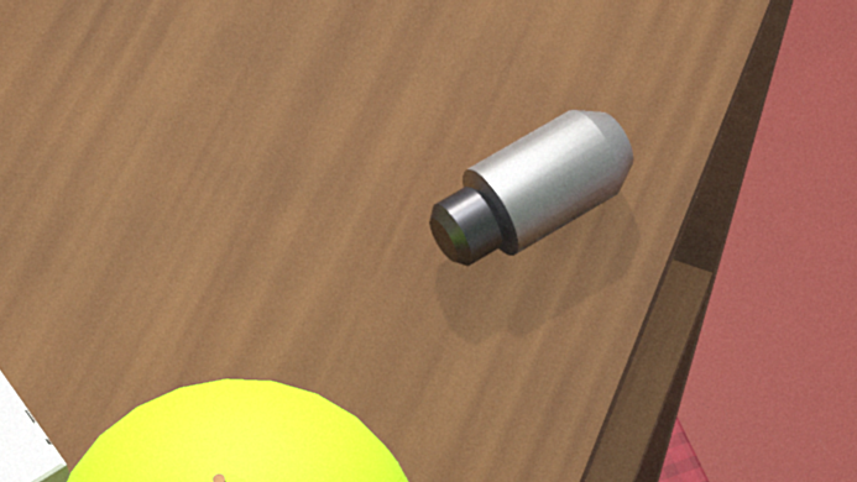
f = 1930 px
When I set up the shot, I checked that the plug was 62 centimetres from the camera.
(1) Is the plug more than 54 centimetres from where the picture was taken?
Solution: Yes.
